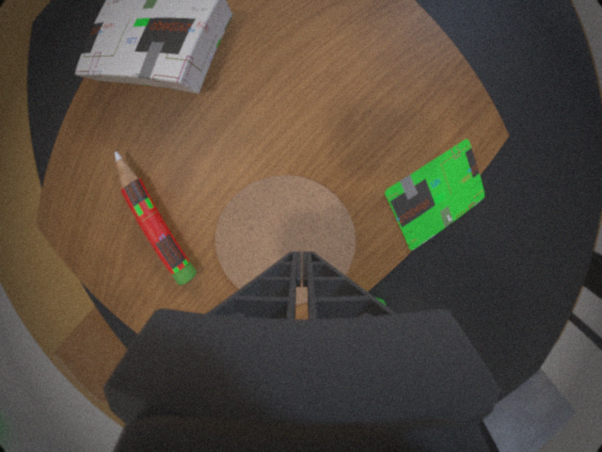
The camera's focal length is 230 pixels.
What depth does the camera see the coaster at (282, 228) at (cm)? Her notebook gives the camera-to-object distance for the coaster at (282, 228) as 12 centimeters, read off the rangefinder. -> 12 centimeters.
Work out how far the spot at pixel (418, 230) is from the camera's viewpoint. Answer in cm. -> Approximately 12.7 centimeters.
